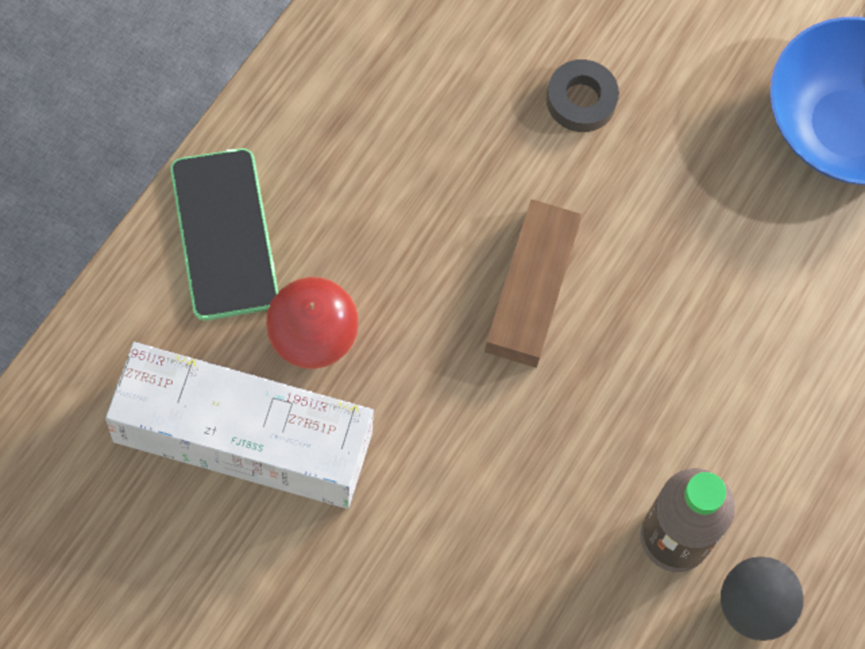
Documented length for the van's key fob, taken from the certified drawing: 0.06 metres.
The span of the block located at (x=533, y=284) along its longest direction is 0.14 metres.
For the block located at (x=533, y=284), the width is 0.05 metres.
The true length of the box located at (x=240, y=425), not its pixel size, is 0.2 metres.
